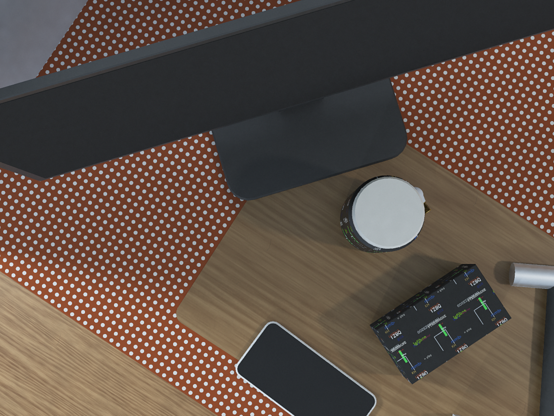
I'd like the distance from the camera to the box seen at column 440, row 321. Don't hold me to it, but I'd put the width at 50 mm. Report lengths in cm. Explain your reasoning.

True size ≈ 8.4 cm
Endpoints: (420, 291), (460, 352)
Apparent size = √((460 − 420)² + (352 − 291)²) = 73 px
Focal length ≈ 890 px
Distance = focal length × true size ÷ apparent size = 890 × 8.4 ÷ 73 = 102.4 cm
